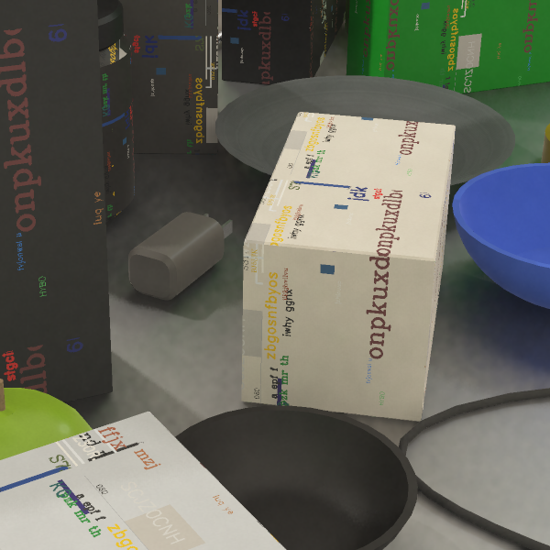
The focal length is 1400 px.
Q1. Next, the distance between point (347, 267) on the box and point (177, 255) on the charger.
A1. About 11.8 centimetres

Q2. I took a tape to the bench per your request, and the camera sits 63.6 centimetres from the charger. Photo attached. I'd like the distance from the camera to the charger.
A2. 63.6 centimetres

